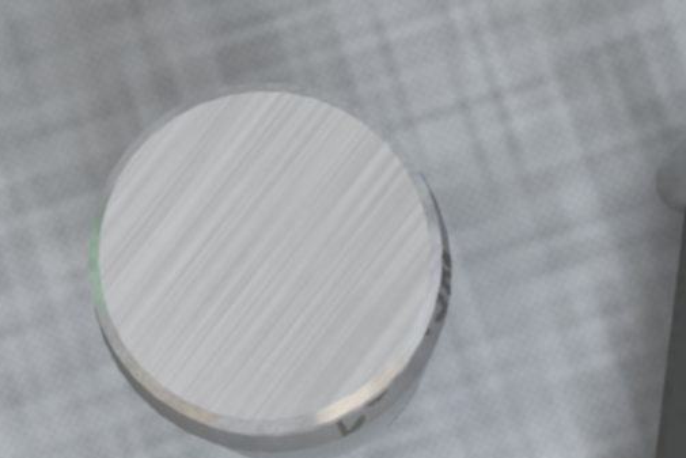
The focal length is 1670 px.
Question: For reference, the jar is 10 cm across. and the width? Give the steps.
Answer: True size = 10.0 cm (from the question)
Answer: 10.0 cm
